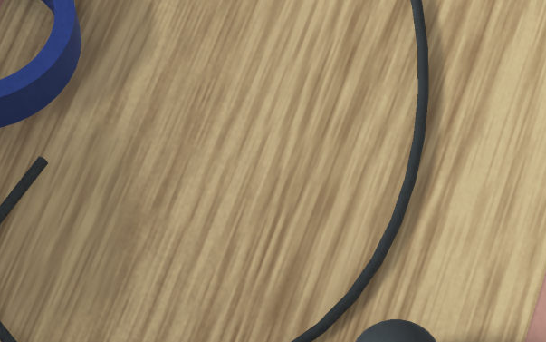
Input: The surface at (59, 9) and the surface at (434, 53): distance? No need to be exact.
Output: Looks like 7 inches.
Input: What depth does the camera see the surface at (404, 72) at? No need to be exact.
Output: The depth is 41 inches.
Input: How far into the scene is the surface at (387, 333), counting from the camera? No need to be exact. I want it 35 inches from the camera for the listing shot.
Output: The depth is 37 inches.
